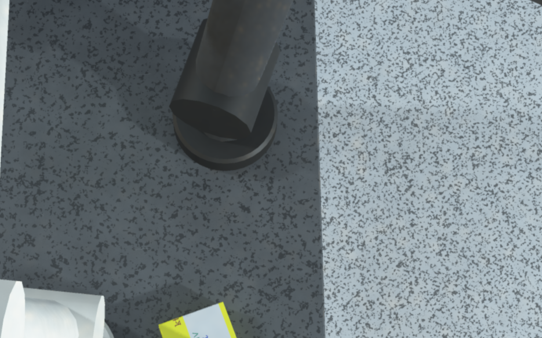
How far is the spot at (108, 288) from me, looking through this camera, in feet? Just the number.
5.3

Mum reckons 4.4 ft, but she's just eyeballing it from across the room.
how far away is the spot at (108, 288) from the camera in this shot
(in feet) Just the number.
5.3

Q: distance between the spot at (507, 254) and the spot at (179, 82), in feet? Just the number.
3.2

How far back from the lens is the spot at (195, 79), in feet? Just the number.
5

